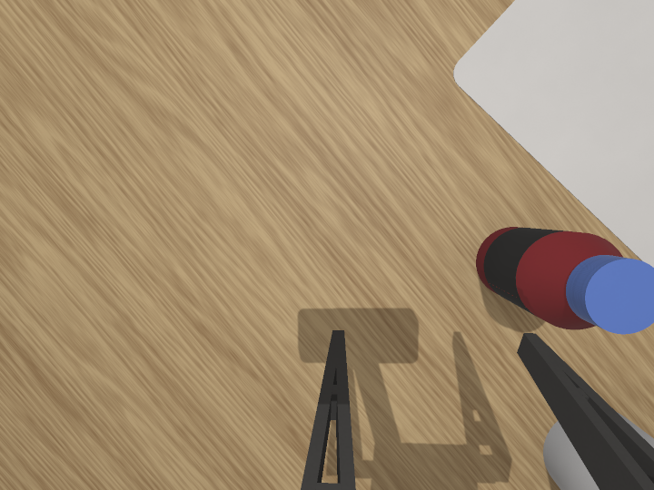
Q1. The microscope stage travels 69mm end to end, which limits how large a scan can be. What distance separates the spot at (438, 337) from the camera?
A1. 250mm.

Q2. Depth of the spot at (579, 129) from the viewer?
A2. 231mm.

